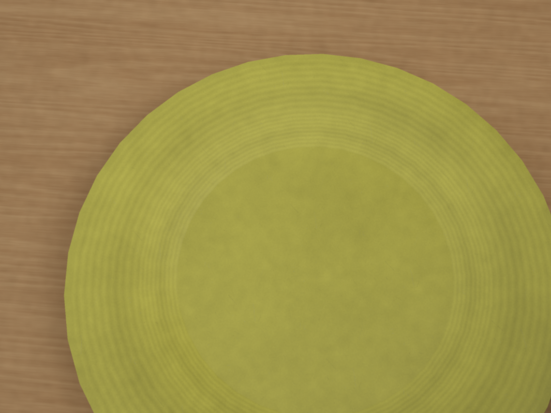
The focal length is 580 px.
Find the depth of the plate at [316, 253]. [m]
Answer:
The camera sees the plate at [316, 253] at a depth of 0.287 m.
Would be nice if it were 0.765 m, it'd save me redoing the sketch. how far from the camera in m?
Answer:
The camera is separated from the plate at [316, 253] by 0.287 m.
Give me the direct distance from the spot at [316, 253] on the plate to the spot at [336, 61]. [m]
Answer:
From the spot at [316, 253] on the plate to the spot at [336, 61] it is 0.105 m.
